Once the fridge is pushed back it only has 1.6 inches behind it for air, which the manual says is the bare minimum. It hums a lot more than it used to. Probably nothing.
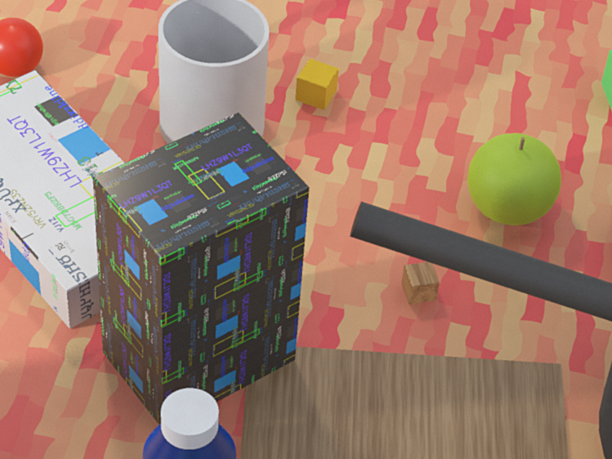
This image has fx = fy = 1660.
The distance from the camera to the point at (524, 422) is 40.8 inches.
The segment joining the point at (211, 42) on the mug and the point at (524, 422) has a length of 14.1 inches.
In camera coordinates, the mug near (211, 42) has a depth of 46.6 inches.
